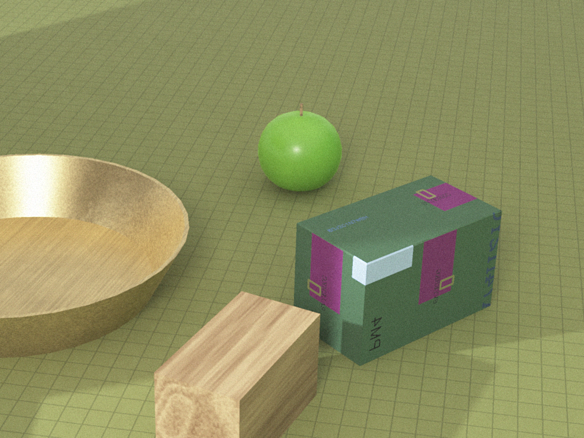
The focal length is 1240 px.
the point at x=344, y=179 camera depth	105.1 cm.
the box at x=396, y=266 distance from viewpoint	78.8 cm.
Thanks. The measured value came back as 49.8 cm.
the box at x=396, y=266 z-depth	49.8 cm.
